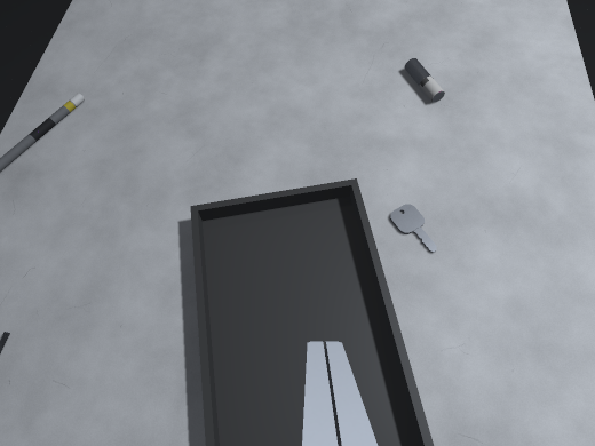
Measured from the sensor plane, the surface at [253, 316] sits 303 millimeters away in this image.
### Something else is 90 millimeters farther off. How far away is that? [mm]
393 millimeters

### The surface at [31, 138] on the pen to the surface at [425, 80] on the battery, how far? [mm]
Approx. 334 millimeters

